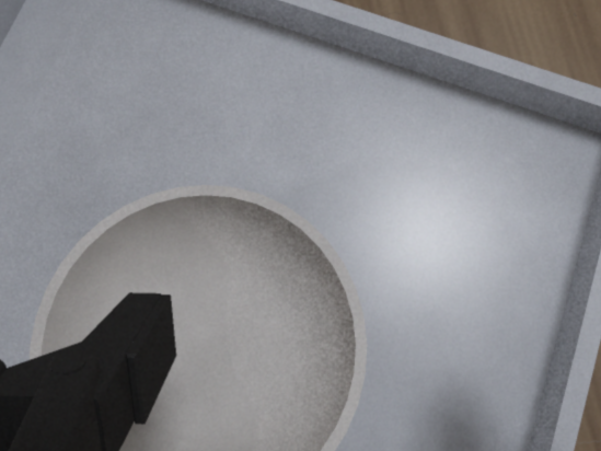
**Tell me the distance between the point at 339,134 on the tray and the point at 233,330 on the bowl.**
approximately 2.9 inches

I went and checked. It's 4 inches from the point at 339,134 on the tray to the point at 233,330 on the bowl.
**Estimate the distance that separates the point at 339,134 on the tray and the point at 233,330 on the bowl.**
4 inches

